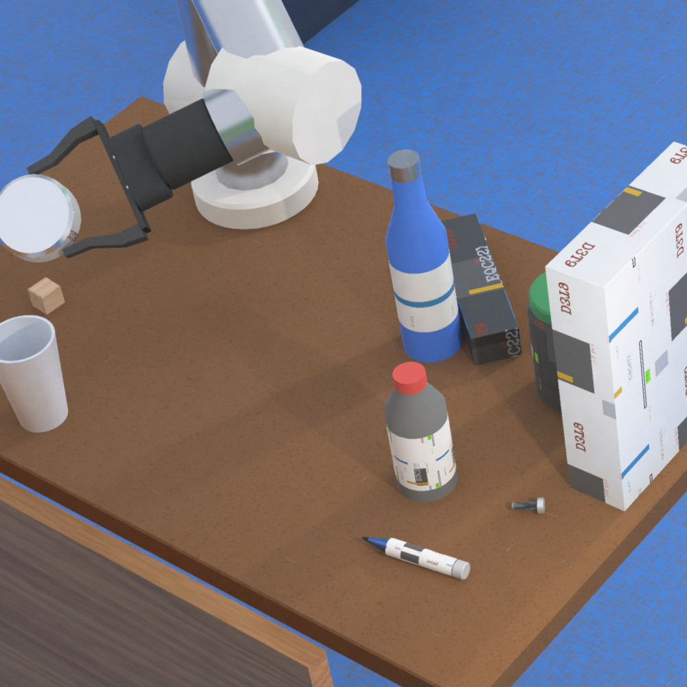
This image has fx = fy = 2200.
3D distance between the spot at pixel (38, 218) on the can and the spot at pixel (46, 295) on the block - 0.17 m
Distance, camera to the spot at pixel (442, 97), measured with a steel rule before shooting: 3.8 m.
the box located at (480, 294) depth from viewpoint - 2.21 m
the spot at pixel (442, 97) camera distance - 3.8 m
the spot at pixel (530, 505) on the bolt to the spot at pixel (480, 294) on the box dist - 0.28 m
